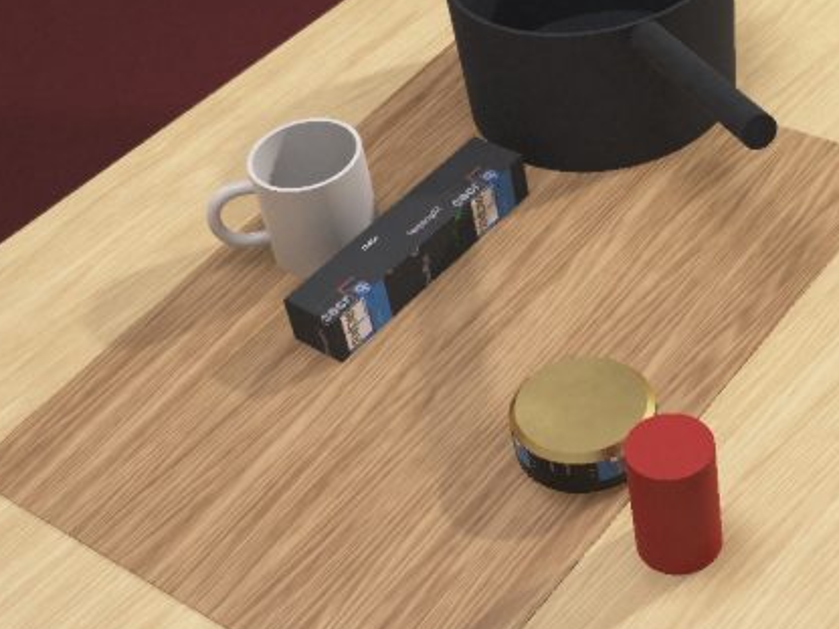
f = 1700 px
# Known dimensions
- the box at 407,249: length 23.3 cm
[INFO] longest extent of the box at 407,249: 23.3 cm
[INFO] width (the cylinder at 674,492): 5.4 cm
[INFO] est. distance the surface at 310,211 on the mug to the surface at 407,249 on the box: 8.2 cm
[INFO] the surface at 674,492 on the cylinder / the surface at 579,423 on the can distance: 12.4 cm
